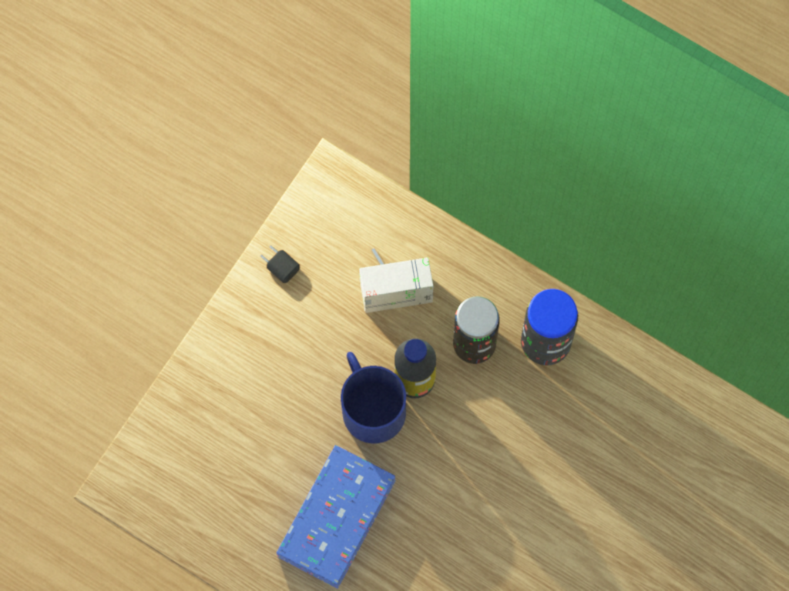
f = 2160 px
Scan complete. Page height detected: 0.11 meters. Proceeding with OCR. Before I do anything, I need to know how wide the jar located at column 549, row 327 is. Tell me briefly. I'd put it at 0.07 meters.
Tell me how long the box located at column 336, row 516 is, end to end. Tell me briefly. My estimate is 0.17 meters.
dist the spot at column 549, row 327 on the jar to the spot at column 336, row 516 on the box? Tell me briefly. I get 0.39 meters.
